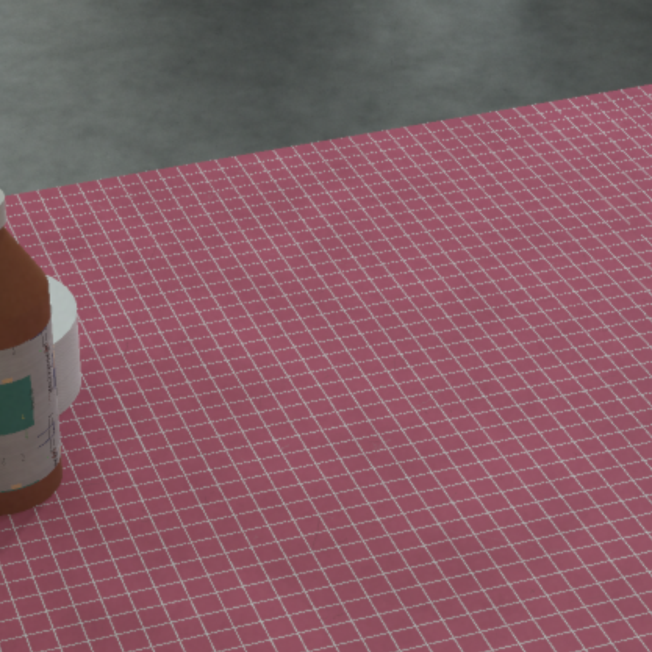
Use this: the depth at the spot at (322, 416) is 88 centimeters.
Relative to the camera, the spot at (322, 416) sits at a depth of 88 centimeters.
